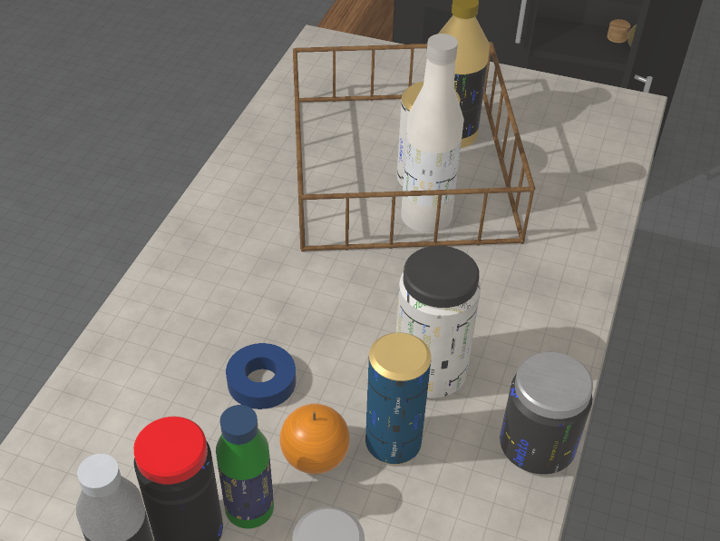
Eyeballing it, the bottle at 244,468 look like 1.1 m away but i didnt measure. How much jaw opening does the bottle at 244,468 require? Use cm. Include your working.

Depth ≈ 79.5 cm
Endpoints: (218, 469), (270, 464)
Apparent span = √((270 − 218)² + (469 − 464)²) = 52 px
Focal length ≈ 960 px
True span = depth × apparent span ÷ focal length = 79.5 × 52 ÷ 960 = 4.3 cm
